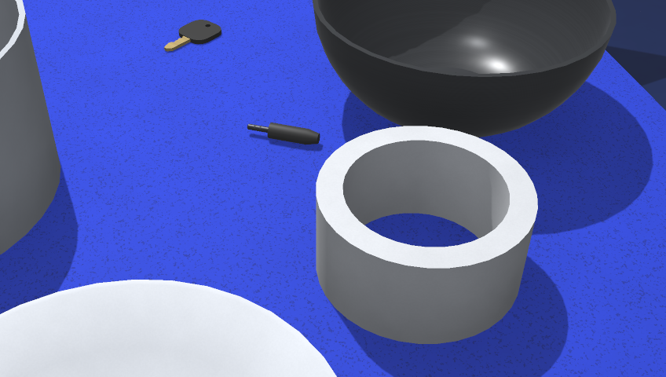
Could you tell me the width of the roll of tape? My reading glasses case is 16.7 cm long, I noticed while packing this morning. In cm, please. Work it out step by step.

Distance from the camera ≈ 34.8 cm
Opposite edges: (316, 234), (531, 234)
Size in pixels = 531 - 316 = 215 px
Focal length ≈ 790 px
Physical size = distance from the camera * size in pixels / focal length = 34.8 * 215 / 790 = 9.5 cm
